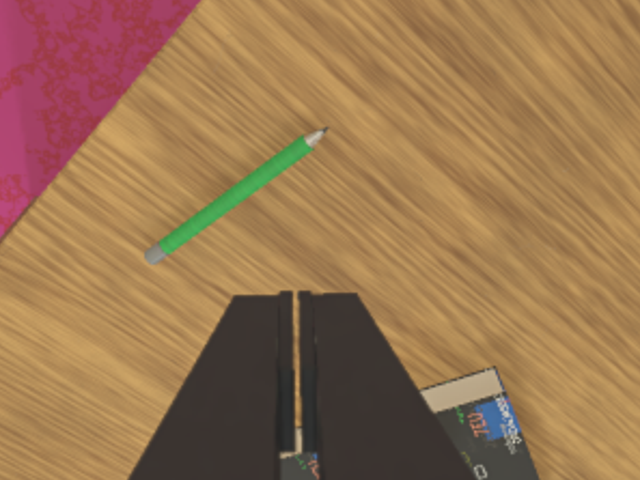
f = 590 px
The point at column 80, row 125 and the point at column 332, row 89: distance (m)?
0.905 m
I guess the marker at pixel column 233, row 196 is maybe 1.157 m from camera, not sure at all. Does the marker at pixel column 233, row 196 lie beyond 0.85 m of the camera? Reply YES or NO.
NO
